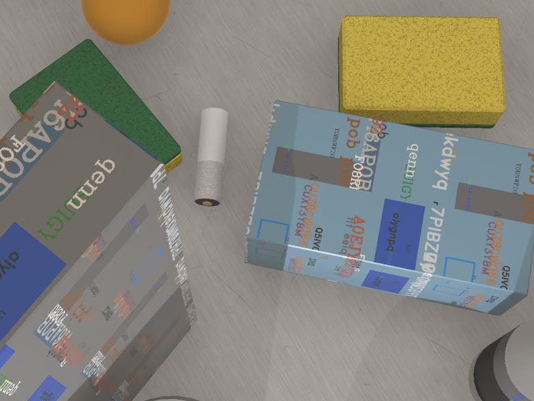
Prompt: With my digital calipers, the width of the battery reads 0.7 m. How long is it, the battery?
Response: ~2.7 inches

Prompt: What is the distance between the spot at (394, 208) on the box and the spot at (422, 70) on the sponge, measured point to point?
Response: ~4.6 inches

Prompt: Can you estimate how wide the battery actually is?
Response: Roughly 0.7 inches. The 0.7 m figure must have the wrong number or unit.

